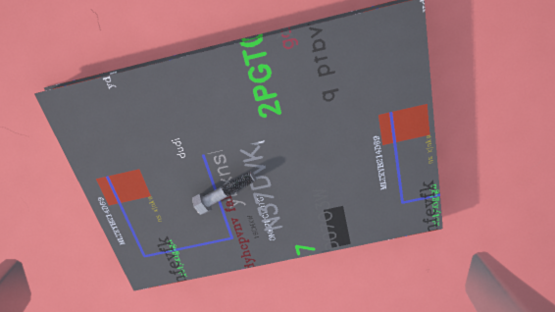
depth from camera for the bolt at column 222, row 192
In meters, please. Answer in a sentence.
The camera is 0.21 m from the bolt at column 222, row 192.
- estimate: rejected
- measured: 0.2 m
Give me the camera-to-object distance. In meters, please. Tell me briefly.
Based on your figure, 0.2 m.
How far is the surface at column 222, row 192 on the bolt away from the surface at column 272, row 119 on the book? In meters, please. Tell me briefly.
Straight line: 0.04 m.
